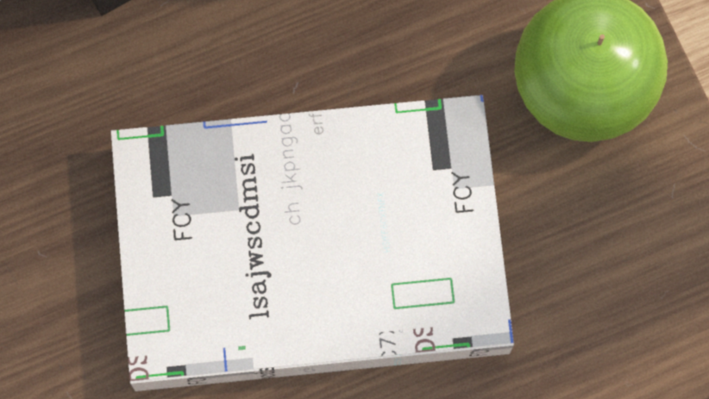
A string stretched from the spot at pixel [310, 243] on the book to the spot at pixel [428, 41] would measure 13.9 centimeters.
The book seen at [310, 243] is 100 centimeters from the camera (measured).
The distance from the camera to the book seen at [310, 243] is 100 centimeters.
